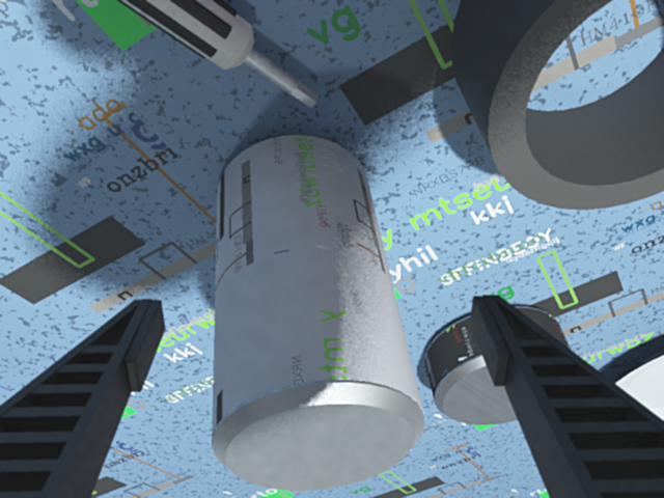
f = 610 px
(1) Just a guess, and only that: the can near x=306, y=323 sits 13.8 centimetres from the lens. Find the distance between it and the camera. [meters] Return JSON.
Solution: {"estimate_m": 0.178}
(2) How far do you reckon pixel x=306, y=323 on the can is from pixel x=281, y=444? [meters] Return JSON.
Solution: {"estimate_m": 0.037}
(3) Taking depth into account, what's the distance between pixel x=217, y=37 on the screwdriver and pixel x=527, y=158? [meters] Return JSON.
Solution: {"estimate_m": 0.111}
